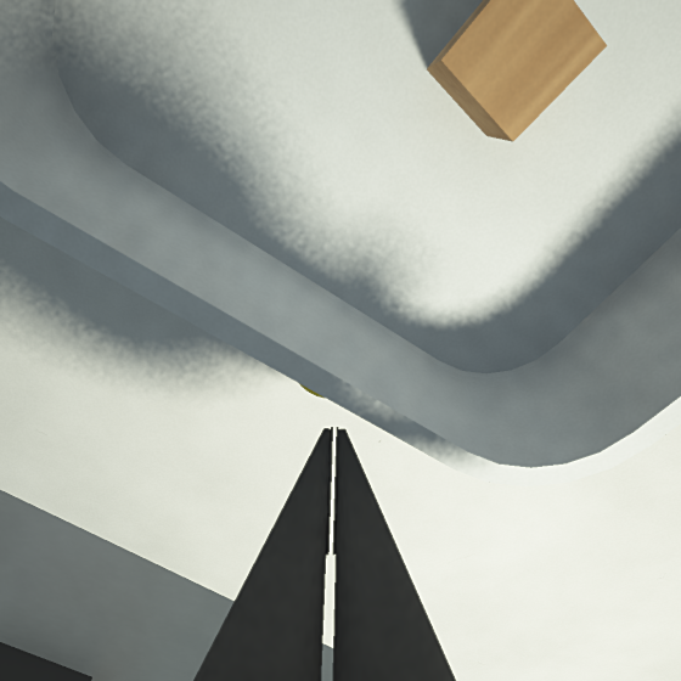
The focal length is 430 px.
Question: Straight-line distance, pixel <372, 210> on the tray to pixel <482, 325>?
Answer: ~4.8 centimetres.

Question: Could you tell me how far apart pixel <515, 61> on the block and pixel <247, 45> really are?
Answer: ~6 centimetres.

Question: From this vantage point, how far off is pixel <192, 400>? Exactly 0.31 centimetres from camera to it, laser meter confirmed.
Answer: 0.31 centimetres can't be right. It looks like about 15.3 centimetres.

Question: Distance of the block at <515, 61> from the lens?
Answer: ~8.1 centimetres.

